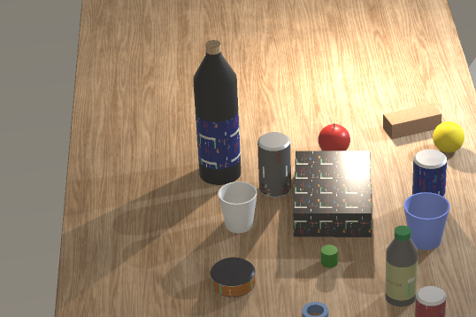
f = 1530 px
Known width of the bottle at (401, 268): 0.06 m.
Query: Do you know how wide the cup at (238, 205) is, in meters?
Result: 0.07 m
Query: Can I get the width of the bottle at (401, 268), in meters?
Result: 0.06 m
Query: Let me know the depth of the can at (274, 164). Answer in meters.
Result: 3.27 m
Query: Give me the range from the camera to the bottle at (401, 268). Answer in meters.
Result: 2.96 m
